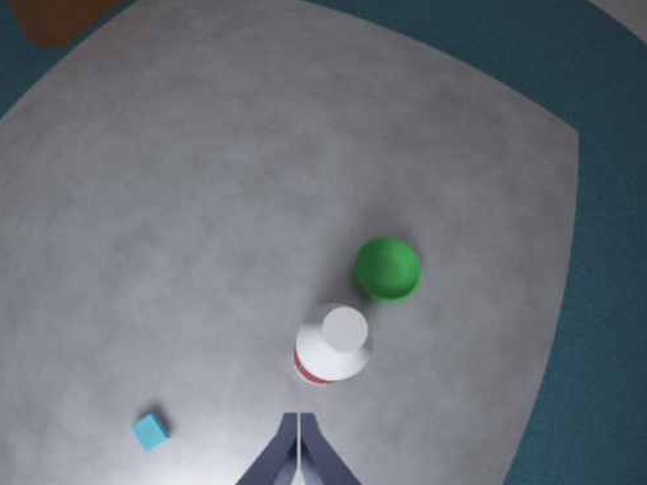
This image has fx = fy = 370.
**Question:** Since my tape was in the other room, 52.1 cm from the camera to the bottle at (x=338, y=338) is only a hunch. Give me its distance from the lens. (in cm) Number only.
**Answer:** 22.8

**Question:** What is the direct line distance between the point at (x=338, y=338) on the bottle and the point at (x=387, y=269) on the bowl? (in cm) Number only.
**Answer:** 19.5

